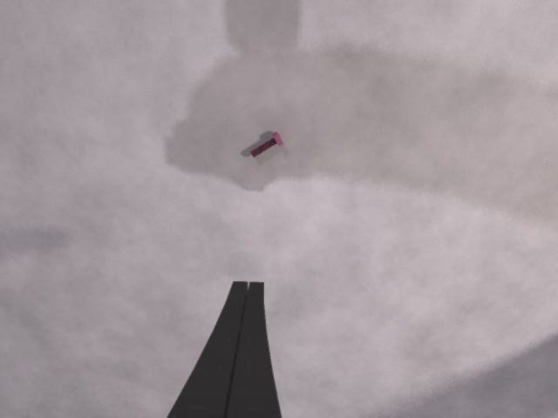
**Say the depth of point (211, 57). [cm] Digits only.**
21.7

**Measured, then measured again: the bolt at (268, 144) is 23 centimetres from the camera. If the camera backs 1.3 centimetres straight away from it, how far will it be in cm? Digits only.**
24.3

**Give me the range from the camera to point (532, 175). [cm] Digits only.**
24.1

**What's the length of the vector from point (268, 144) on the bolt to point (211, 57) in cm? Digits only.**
7.6

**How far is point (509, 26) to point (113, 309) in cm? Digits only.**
42

